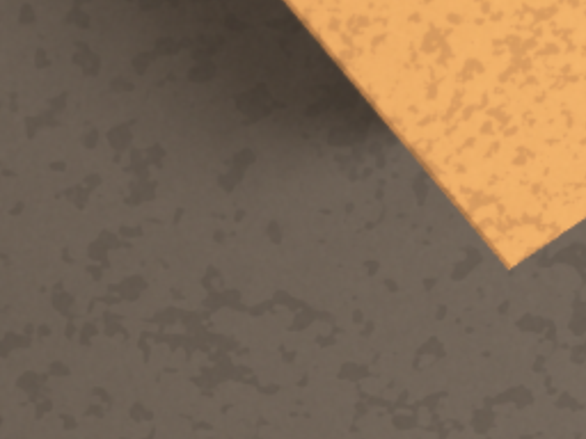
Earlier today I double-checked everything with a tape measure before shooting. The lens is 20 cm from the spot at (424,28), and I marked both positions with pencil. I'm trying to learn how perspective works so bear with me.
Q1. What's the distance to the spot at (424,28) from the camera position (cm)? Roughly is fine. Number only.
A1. 20

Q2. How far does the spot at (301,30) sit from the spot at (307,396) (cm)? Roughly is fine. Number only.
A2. 13

